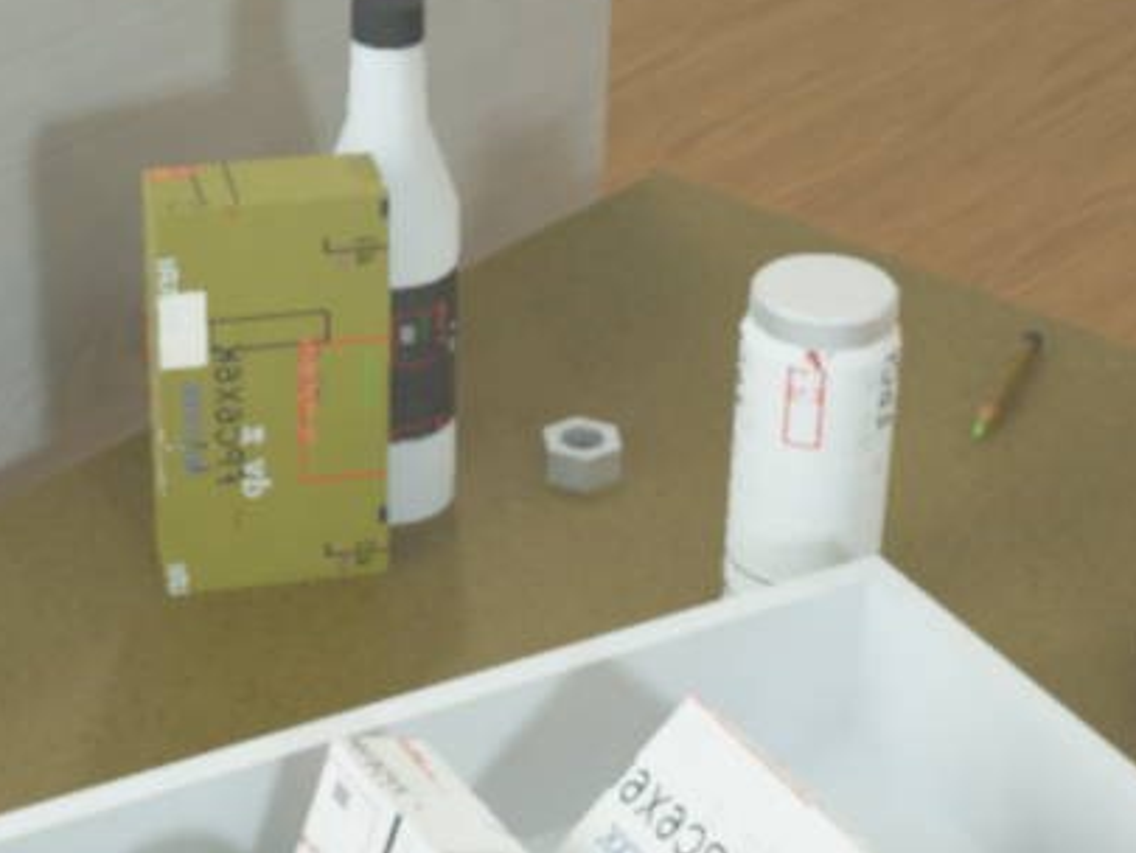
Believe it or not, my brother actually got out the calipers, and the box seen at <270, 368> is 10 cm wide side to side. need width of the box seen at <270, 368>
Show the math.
Actual size ≈ 10.0 cm, as given
Answer: 10.0 cm
